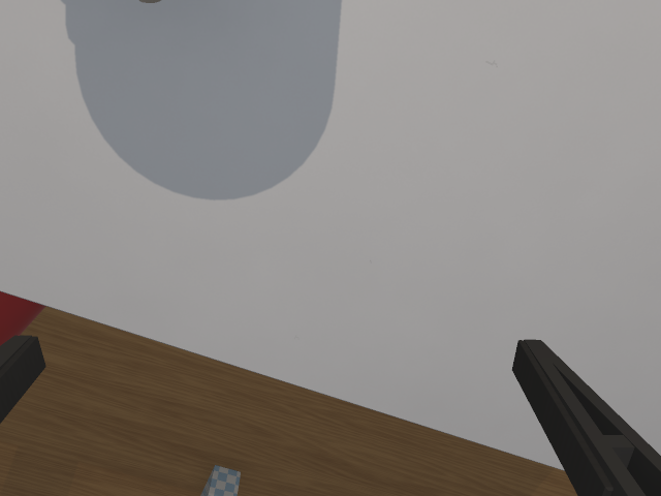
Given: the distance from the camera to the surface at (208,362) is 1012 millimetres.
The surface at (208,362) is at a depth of 1012 millimetres.
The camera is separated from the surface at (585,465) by 59 millimetres.
